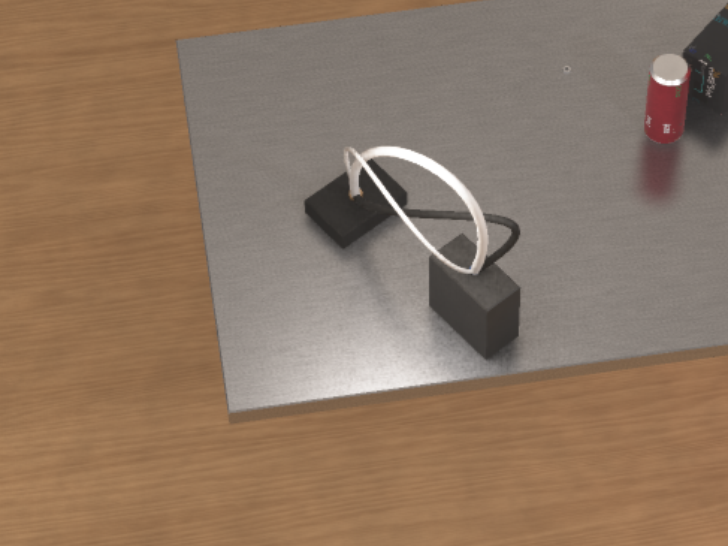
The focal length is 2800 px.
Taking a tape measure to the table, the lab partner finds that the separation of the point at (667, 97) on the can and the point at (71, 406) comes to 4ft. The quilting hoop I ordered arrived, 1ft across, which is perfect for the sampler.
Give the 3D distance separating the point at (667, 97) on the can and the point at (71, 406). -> 4ft
